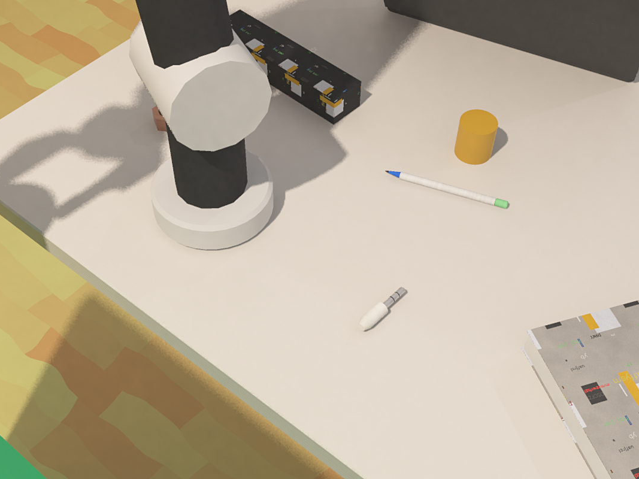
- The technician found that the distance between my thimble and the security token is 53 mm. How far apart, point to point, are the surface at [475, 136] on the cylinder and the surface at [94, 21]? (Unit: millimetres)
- Around 1553 mm
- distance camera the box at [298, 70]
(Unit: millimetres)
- Around 967 mm
